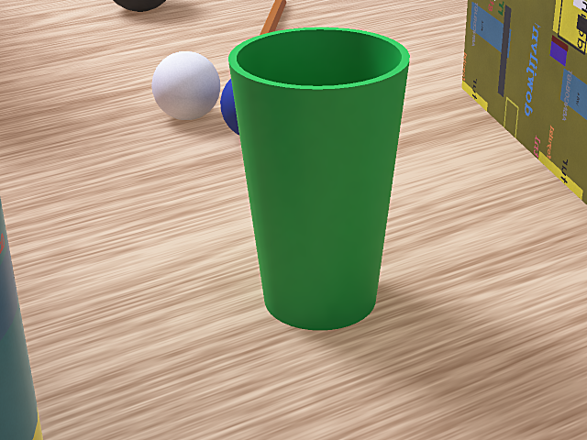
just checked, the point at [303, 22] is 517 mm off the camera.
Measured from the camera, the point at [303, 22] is 517 mm away.
